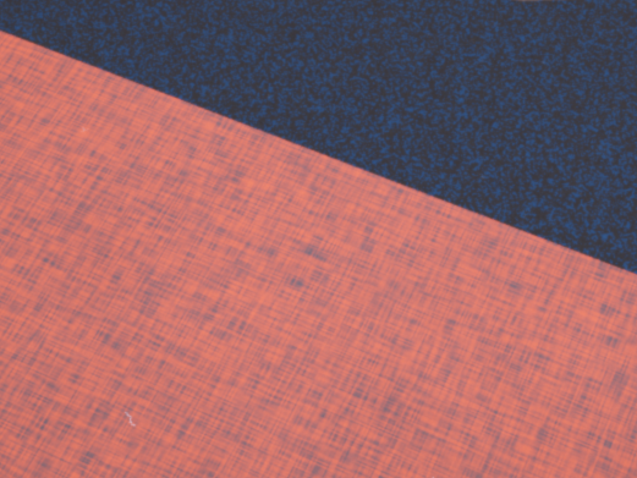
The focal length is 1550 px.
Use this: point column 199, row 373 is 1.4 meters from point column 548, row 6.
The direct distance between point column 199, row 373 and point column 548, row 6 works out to 1.4 meters.
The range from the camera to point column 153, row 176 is 0.787 meters.
